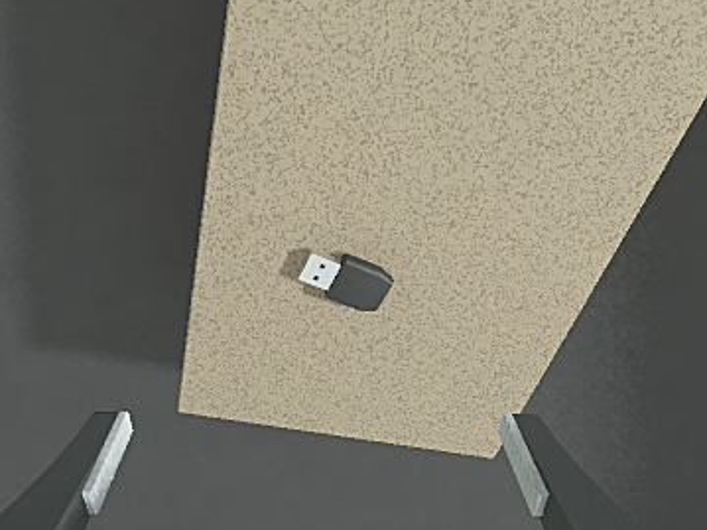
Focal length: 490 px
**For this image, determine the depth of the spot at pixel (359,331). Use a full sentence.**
The distance from the camera to the spot at pixel (359,331) is 200 millimeters.

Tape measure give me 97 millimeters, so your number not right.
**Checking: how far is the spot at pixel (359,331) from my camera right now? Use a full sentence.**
Measured from the camera, the spot at pixel (359,331) is 97 millimeters away.

